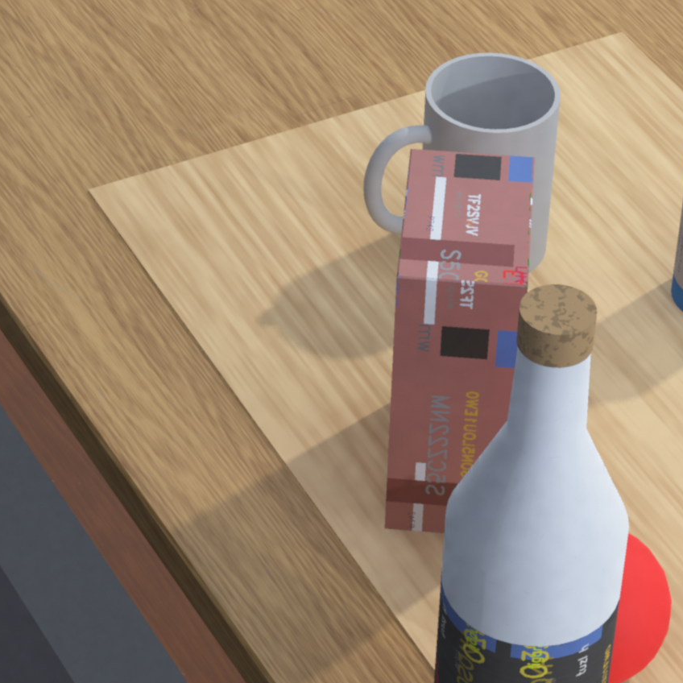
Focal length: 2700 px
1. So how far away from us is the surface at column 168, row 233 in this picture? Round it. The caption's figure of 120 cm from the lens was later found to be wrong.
about 155 cm
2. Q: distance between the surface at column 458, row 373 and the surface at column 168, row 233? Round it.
about 30 cm
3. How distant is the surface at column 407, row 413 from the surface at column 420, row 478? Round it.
about 4 cm
